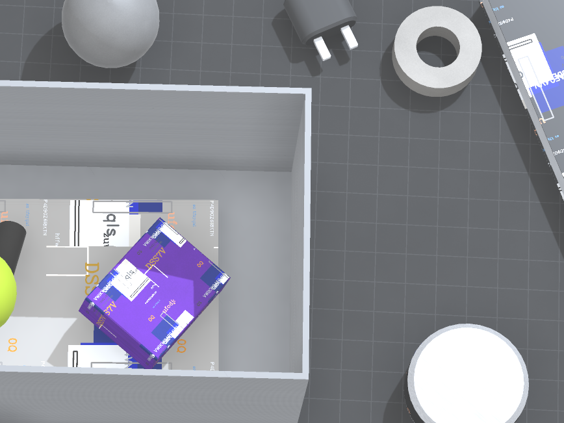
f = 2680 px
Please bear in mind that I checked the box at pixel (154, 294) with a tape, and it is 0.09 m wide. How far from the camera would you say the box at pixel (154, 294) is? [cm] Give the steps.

Actual size = 9.0 cm, as given
Endpoints: (112, 340), (195, 247)
Size in pixels = sqrt((195 - 112)^2 + (340 - 247)^2) = 125 px
Depth = focal length * actual size / size in pixels = 2680 * 9.0 / 125 = 193.0 cm
